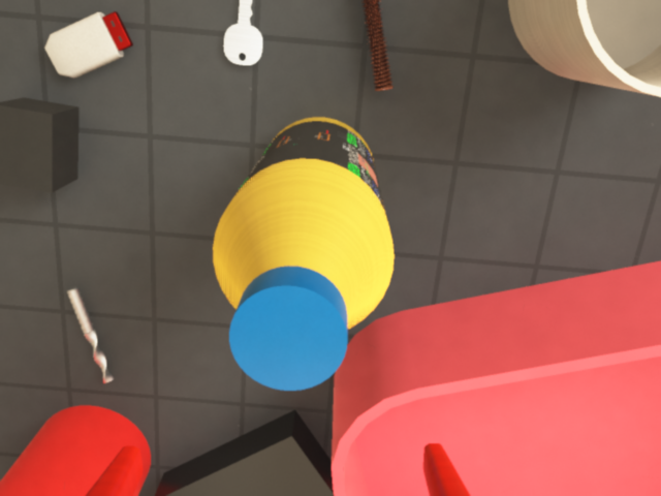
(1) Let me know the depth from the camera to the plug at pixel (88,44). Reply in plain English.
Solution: Around 0.293 m.
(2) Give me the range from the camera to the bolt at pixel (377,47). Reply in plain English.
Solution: About 0.287 m.
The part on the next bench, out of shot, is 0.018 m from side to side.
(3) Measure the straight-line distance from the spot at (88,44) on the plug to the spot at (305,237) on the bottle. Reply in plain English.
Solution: That's roughly 0.196 m.
